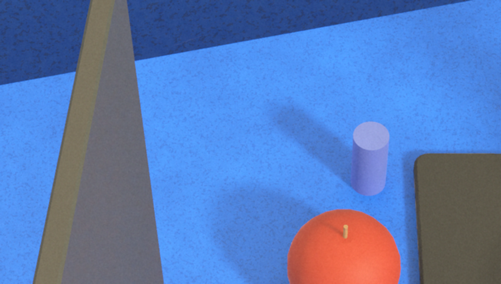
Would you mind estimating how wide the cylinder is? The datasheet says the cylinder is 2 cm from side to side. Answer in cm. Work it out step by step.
Real size = 2.0 cm, as given
So the width is 2.0 cm.
